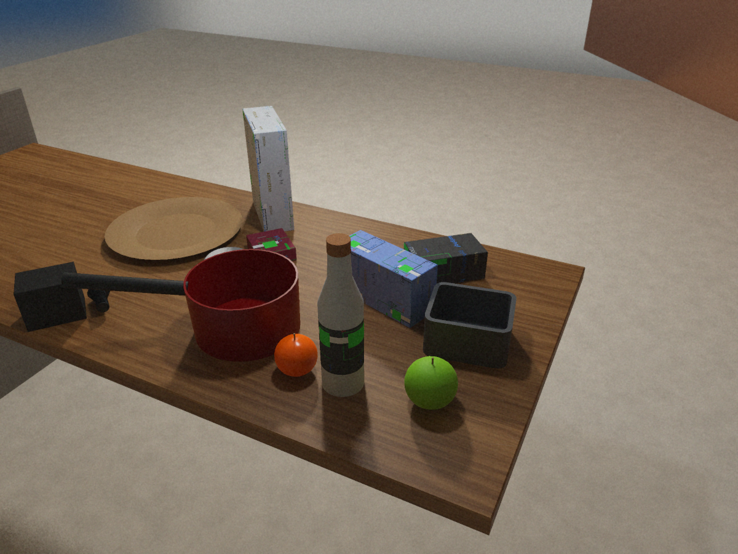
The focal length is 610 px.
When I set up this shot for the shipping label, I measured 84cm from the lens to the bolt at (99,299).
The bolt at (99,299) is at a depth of 84cm.
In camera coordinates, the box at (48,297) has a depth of 80cm.
